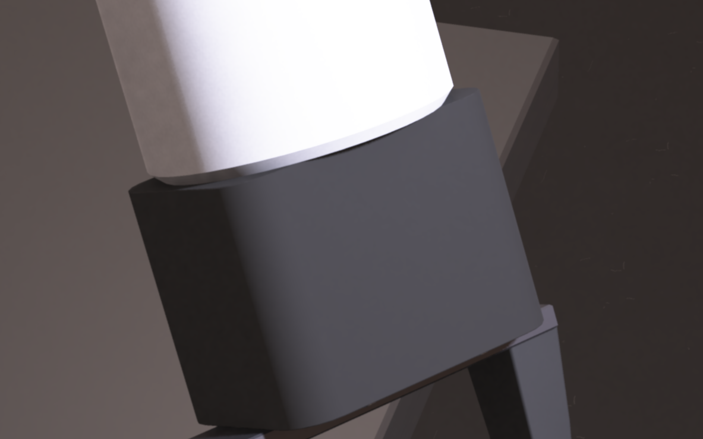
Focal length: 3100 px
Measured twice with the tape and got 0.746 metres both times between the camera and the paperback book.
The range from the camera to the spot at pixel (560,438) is 0.759 metres.
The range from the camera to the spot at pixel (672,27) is 2.974 metres.
